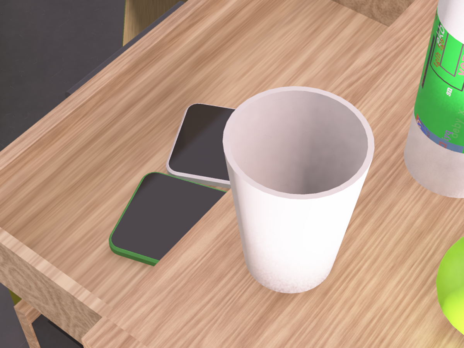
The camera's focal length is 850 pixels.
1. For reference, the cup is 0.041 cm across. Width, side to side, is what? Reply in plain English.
I think there's been a mix-up: it looks like 6.7 cm, not 0.041 cm.
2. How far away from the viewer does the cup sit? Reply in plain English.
Depth: 46 cm.
